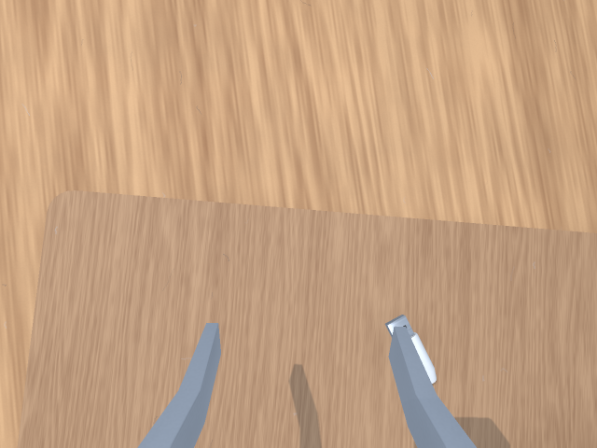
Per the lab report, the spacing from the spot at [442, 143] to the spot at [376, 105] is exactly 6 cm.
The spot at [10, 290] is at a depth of 27 cm.
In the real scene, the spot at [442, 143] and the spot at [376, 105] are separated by 6 cm, point to point.
